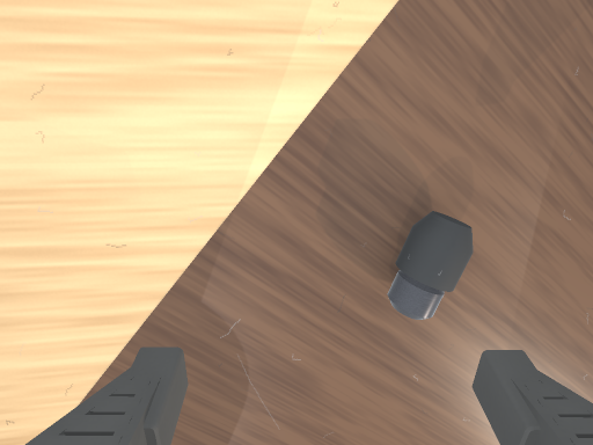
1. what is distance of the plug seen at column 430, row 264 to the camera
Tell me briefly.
Depth: 126 mm.
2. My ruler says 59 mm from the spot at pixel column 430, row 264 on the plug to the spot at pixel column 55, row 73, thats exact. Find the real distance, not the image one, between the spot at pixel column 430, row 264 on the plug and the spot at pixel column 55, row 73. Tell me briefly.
59 mm
